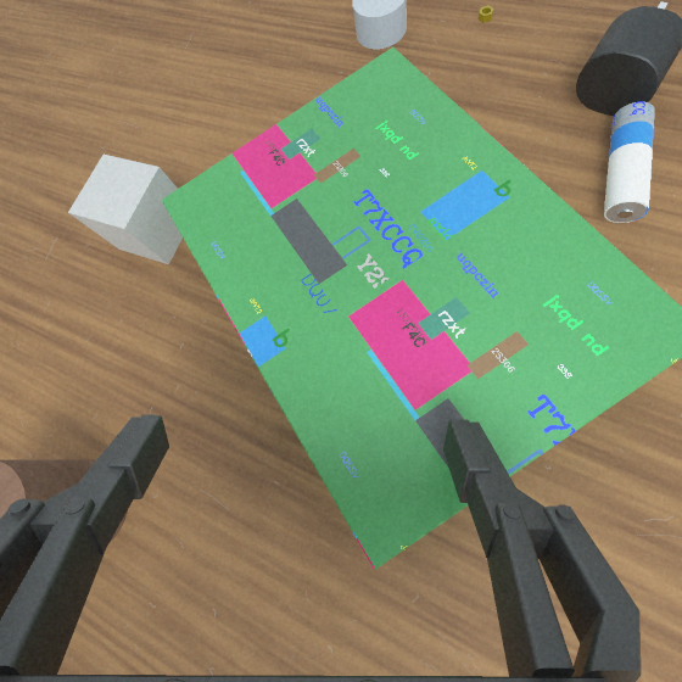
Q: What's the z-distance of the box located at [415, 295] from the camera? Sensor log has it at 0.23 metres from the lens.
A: The box located at [415, 295] has a depth from the camera of 0.23 metres.
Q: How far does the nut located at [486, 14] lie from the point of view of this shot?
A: The camera is separated from the nut located at [486, 14] by 0.356 metres.
